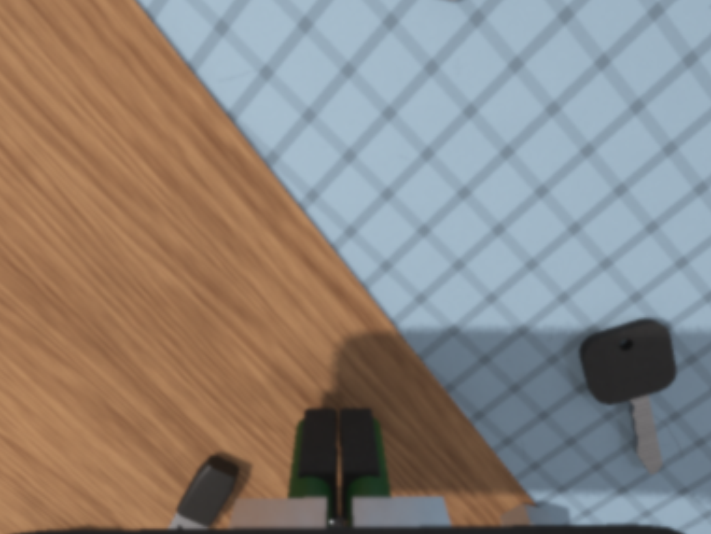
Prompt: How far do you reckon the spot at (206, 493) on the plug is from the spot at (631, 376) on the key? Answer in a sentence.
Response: Taking depth into account, the spot at (206, 493) on the plug and the spot at (631, 376) on the key are 5.5 in apart.

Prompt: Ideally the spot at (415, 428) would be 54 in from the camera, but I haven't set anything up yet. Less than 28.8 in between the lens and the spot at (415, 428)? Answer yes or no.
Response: yes

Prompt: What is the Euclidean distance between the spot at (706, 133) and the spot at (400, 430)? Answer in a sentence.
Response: The vector from the spot at (706, 133) to the spot at (400, 430) has a length of 4.6 in.

